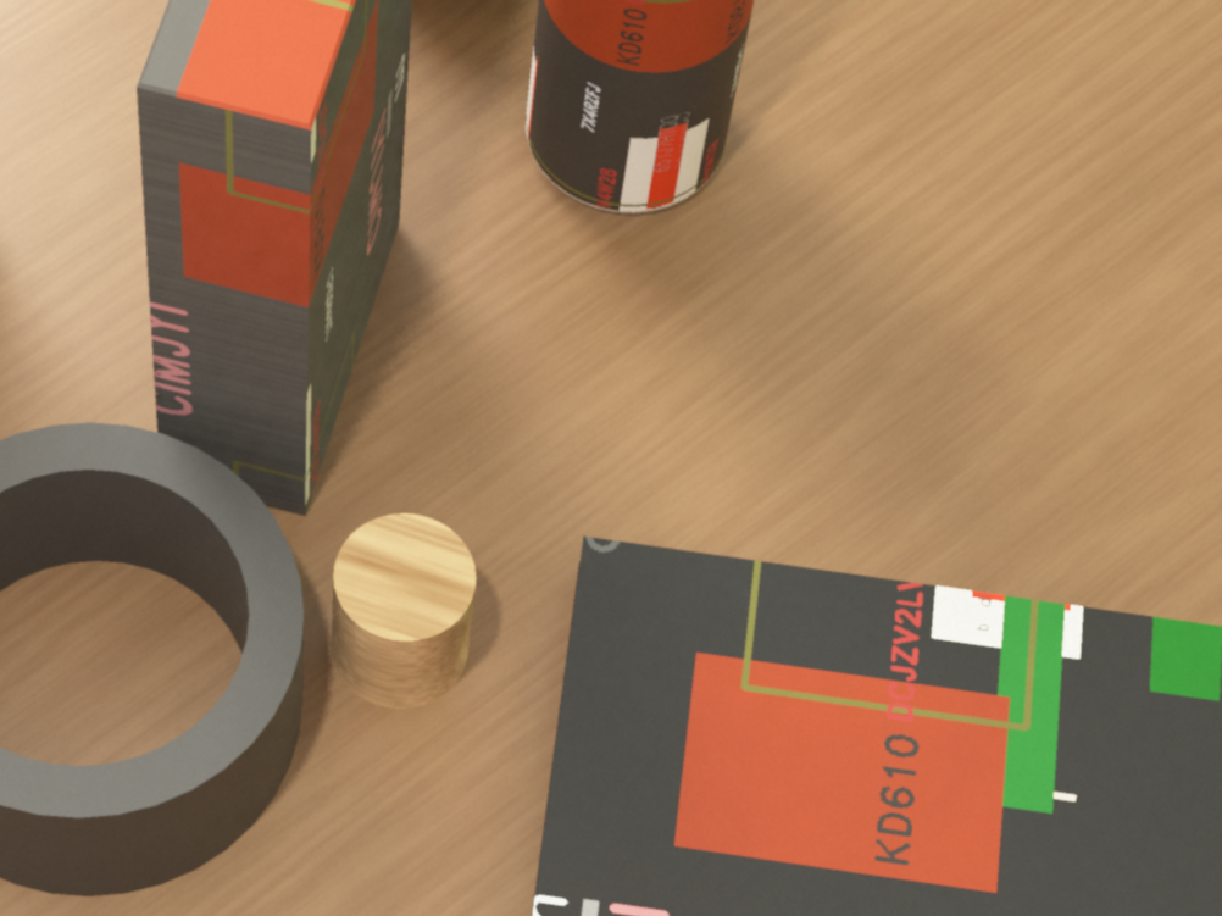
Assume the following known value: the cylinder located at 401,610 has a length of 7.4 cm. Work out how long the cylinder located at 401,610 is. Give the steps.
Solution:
Actual span ≈ 7.4 cm (given)
So the length is 7.4 cm.
